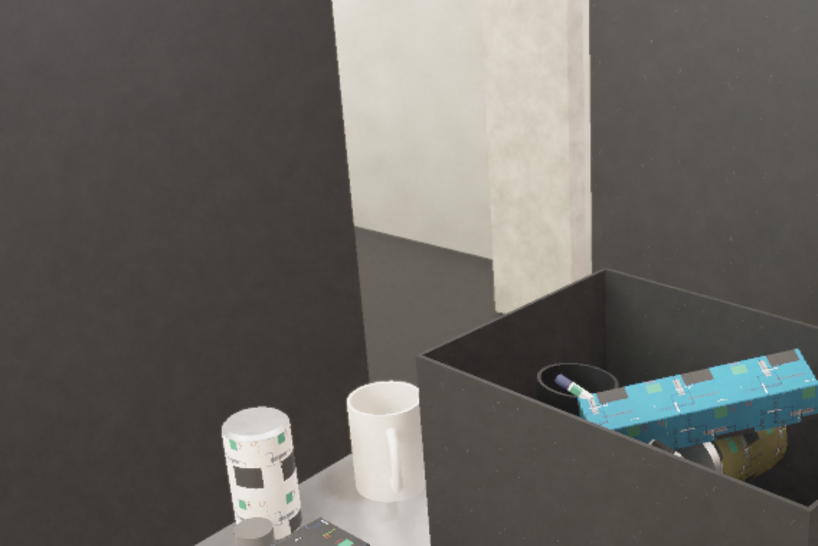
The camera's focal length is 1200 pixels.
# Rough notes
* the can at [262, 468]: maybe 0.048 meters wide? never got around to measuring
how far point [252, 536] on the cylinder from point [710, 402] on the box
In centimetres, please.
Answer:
45
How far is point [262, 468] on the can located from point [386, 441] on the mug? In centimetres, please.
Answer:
13.5
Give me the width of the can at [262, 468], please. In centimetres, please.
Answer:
6.3
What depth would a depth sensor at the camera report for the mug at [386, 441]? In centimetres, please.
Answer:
121.3
